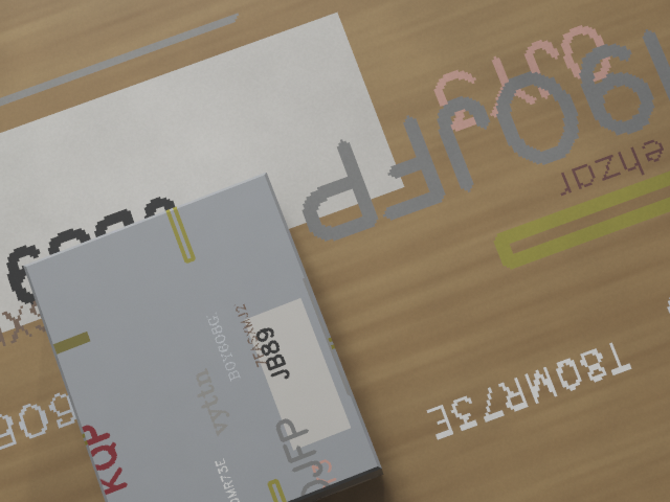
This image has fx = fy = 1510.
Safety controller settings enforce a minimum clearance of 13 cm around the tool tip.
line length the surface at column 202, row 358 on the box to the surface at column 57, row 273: 4 cm
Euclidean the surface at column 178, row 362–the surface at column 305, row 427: 4 cm
